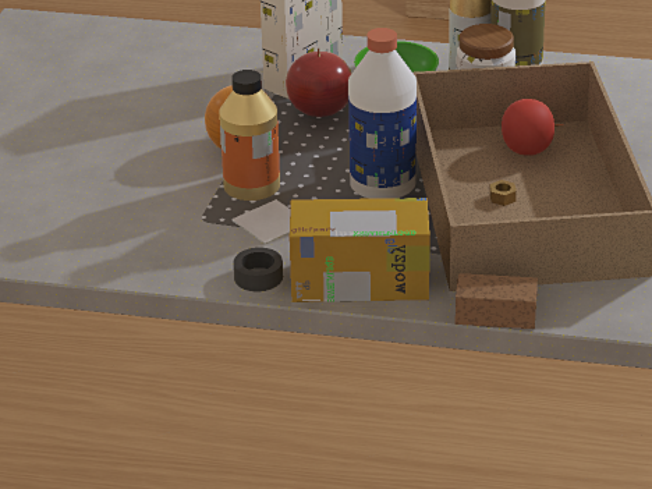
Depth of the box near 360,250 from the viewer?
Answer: Roughly 1.77 metres
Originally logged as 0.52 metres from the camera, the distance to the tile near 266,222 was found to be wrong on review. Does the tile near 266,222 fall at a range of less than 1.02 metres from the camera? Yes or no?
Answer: No
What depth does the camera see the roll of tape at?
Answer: Roughly 1.81 metres
